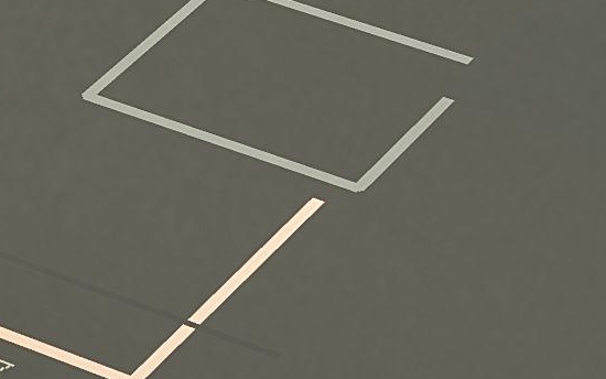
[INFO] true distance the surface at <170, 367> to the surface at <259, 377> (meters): 0.011
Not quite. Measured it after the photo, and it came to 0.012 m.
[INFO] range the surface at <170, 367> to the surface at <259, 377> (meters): 0.012
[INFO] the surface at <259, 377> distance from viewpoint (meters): 0.459
